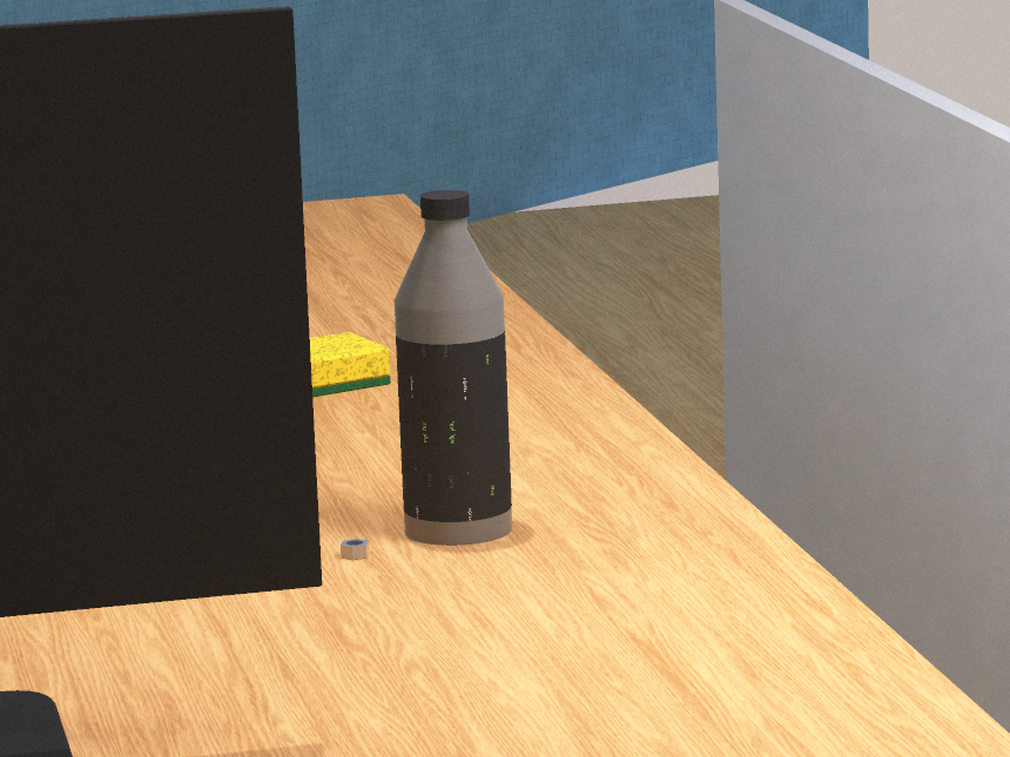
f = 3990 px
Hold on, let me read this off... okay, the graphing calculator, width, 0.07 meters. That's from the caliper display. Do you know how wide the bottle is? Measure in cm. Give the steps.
Depth ≈ 245.9 cm
Opposite edges: (397, 370), (505, 365)
Size in the image = sqrt((505 - 397)^2 + (370 - 365)^2) = 108 px
Physical size = depth * size in the image / focal length = 245.9 * 108 / 3990 = 6.7 cm
